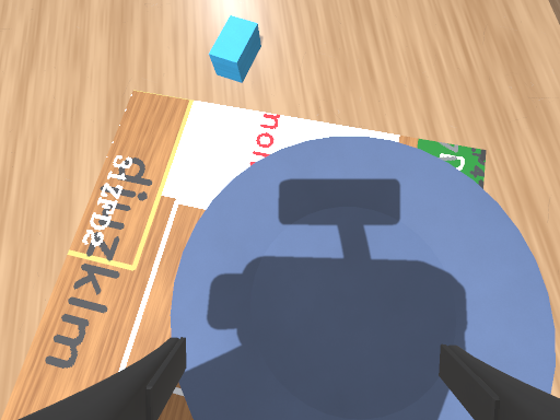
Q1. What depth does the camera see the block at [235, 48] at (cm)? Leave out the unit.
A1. 24.5

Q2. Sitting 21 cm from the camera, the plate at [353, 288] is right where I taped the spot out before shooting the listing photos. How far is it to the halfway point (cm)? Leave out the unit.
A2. 10.5

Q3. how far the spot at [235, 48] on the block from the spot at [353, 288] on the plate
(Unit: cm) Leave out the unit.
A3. 20.4

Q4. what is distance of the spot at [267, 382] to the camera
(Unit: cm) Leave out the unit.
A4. 19.7

